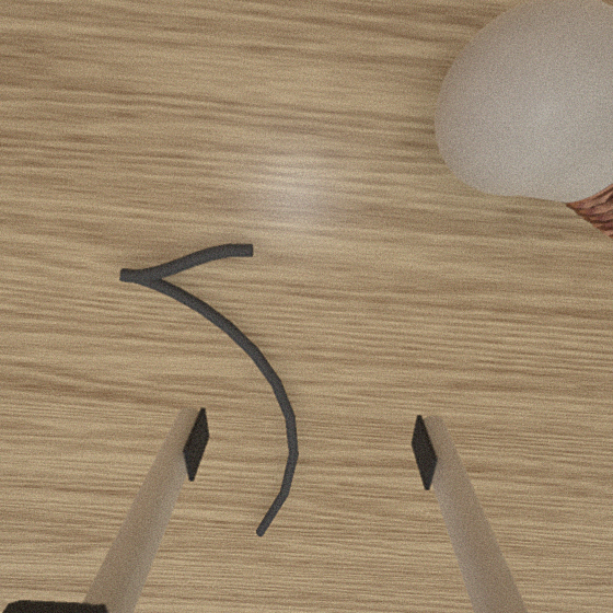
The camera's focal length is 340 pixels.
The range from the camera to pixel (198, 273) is 15cm.
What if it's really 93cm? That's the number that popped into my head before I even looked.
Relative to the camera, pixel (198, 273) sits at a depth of 15cm.
